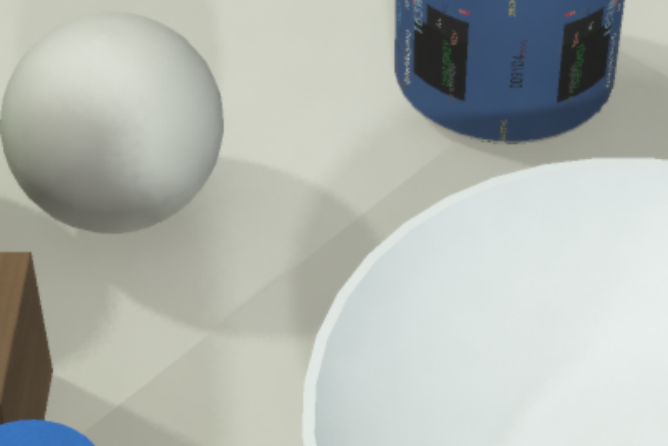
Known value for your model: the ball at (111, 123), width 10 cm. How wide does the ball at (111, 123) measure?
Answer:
10 cm
